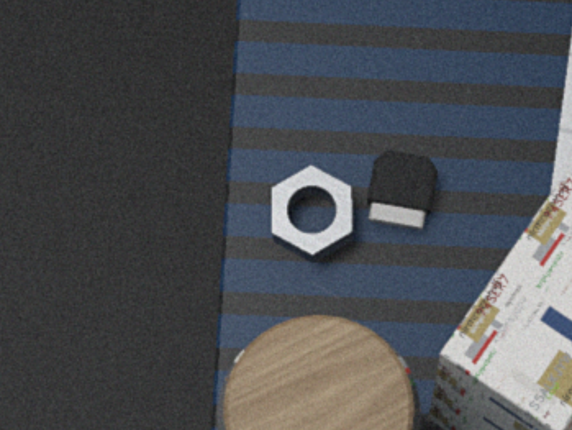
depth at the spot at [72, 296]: 1914mm
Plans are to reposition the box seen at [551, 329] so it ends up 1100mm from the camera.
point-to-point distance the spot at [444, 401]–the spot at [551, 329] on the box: 106mm
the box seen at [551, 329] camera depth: 1108mm
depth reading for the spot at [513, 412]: 1119mm
